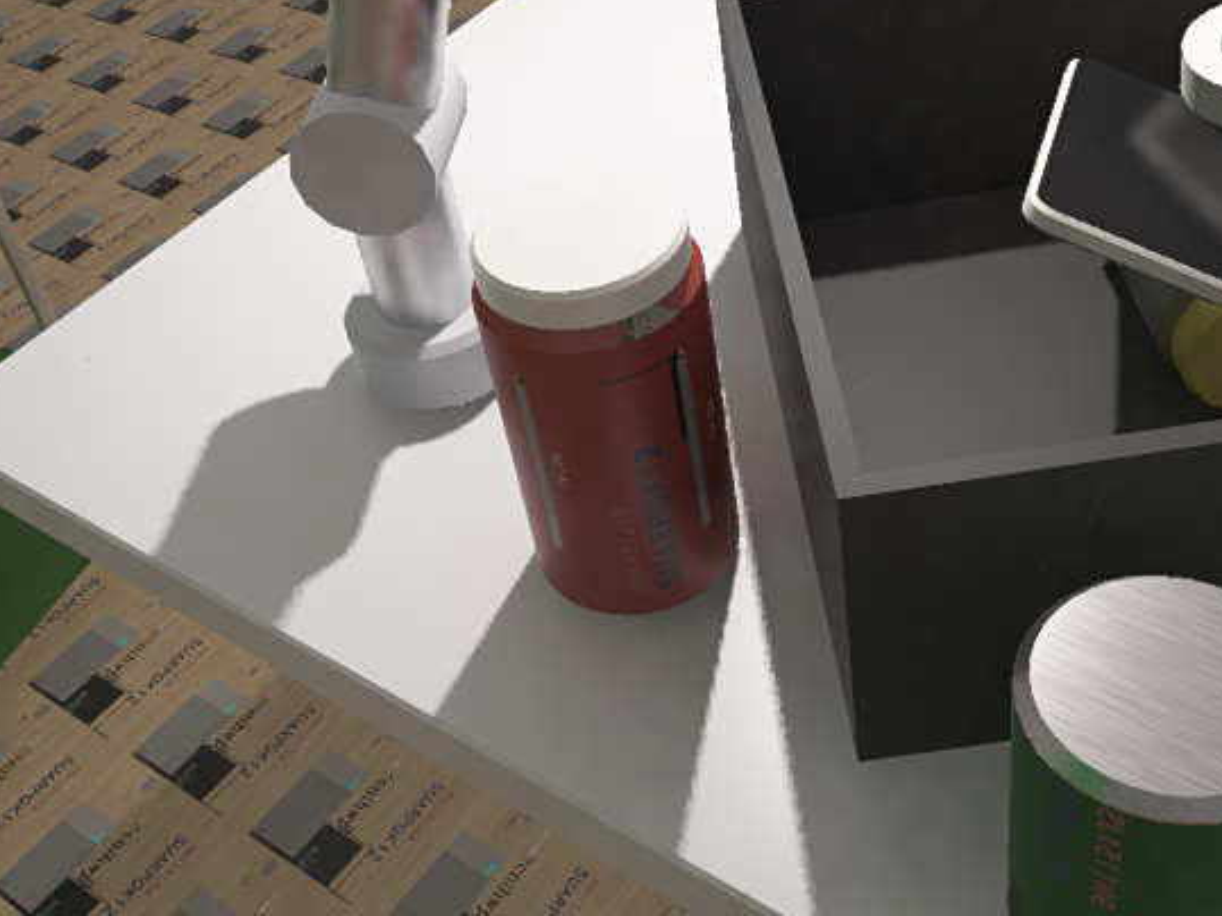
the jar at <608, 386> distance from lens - 49.5 centimetres
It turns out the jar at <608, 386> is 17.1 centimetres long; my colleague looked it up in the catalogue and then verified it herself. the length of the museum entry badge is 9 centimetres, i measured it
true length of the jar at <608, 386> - 17.1 centimetres
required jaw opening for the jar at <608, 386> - 7.9 centimetres
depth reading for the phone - 59.6 centimetres
